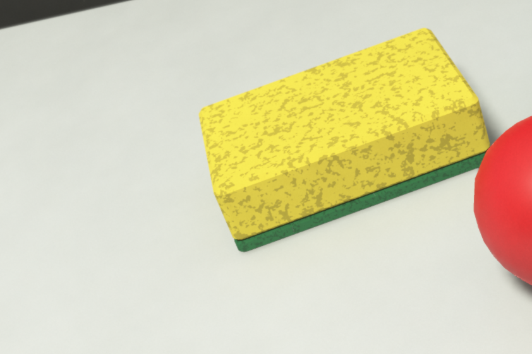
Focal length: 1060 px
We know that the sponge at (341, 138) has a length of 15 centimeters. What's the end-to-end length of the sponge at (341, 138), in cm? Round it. It's 15 centimeters long.
